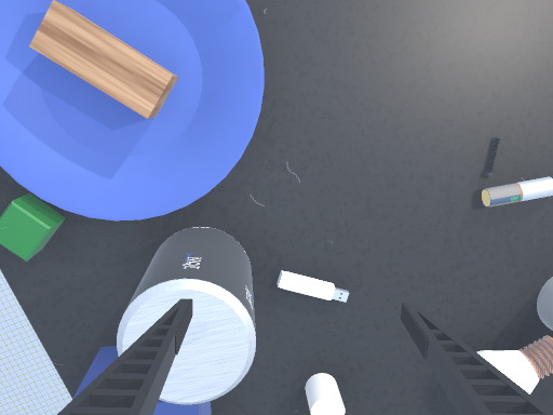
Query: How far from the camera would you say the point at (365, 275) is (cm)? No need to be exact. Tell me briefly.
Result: It's roughly 37 centimetres from the lens.
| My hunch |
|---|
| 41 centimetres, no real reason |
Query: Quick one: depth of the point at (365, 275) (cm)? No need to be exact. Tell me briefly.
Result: 37 centimetres.
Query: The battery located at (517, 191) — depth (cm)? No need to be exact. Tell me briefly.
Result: About 35 centimetres from the camera.
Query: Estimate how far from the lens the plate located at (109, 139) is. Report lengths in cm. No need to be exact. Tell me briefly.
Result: The plate located at (109, 139) sits about 33 centimetres away.
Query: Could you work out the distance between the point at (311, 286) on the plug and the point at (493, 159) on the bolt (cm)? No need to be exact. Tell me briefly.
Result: My estimate is 16 centimetres.
